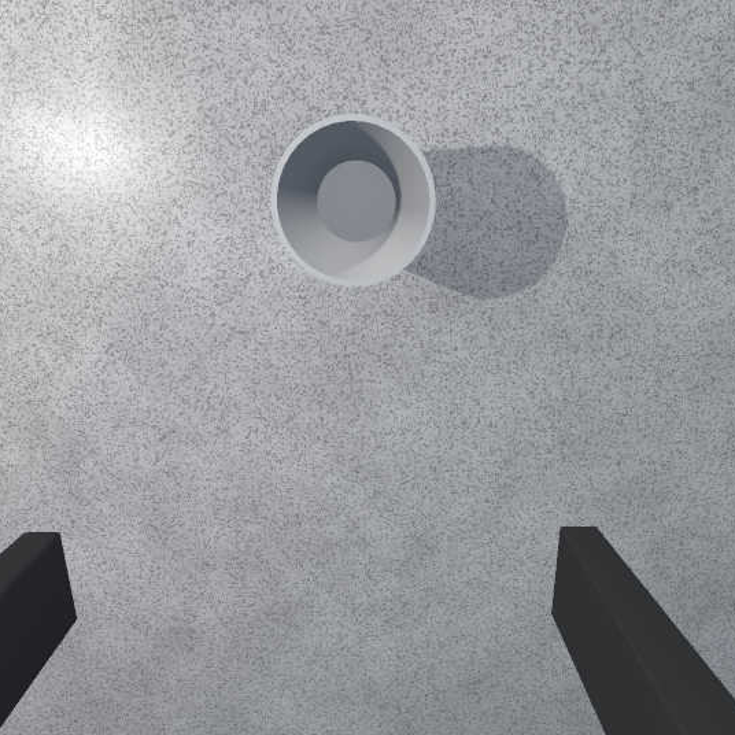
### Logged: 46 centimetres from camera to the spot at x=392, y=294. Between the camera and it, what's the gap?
46 centimetres

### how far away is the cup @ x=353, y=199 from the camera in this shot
approximately 43.3 centimetres

